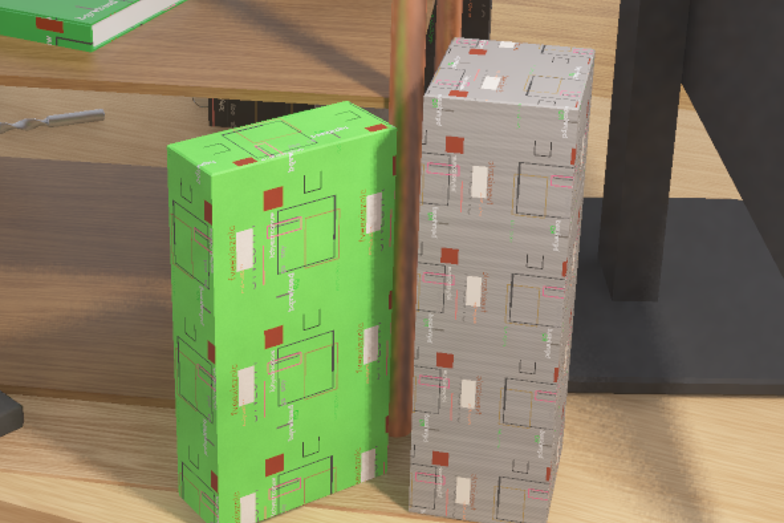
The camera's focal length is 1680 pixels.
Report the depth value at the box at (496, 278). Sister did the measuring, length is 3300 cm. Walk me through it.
3300 cm can't be right, so I'll go by the picture.
Actual size ≈ 21.5 cm
Opposite edges: (472, 520), (512, 43)
Apparent size = √((512 − 472)² + (520 − 43)²) = 479 px
Distance from the camera = focal length × actual size / apparent size = 1680 × 21.5 / 479 = 75.4 cm
